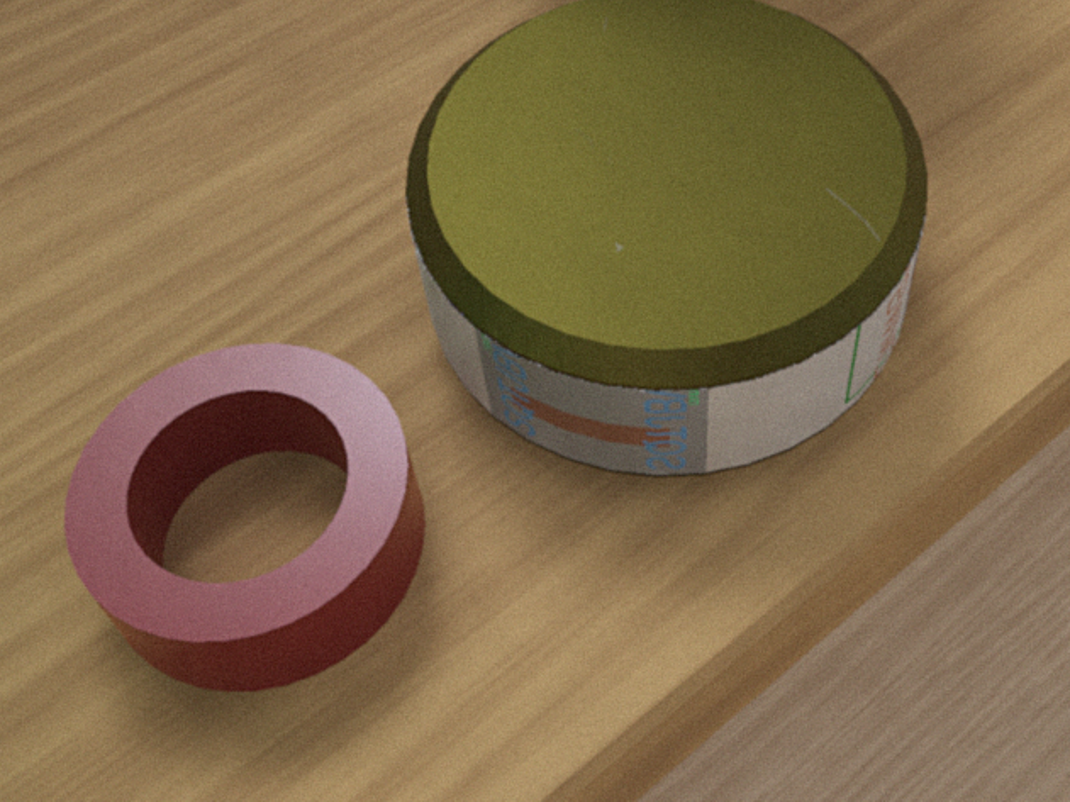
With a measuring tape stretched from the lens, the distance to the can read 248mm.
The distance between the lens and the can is 248mm.
